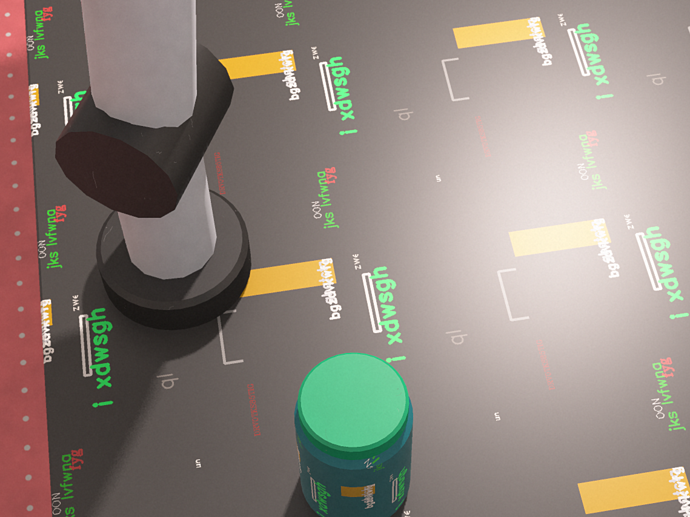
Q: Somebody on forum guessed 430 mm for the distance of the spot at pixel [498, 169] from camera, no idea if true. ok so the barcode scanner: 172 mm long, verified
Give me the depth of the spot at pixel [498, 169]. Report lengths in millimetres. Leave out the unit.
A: 1072
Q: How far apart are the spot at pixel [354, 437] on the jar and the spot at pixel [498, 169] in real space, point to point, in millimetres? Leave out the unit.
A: 317
